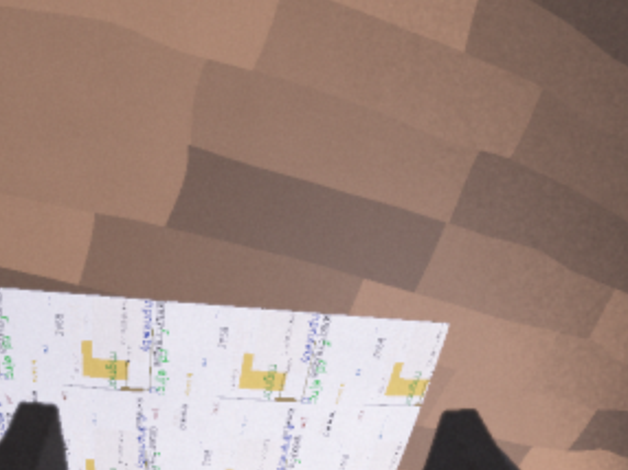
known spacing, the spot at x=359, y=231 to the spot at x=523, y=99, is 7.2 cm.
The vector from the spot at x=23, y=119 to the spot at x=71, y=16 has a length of 3.4 cm.
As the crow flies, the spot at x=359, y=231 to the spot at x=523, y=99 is 7.2 cm.
